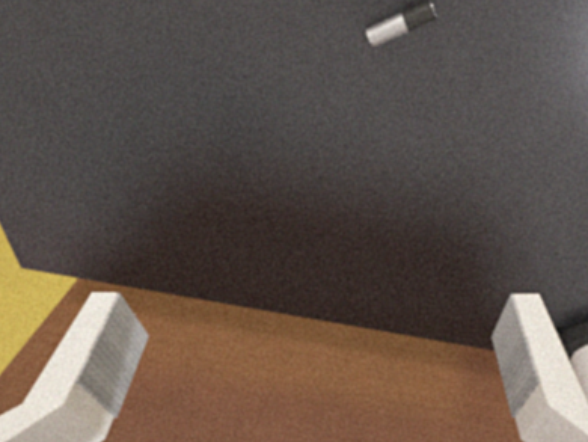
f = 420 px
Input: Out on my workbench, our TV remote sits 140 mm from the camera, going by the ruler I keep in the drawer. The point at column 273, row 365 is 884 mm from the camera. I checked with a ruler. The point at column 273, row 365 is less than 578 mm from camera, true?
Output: No
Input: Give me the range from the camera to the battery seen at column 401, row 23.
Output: Depth: 372 mm.
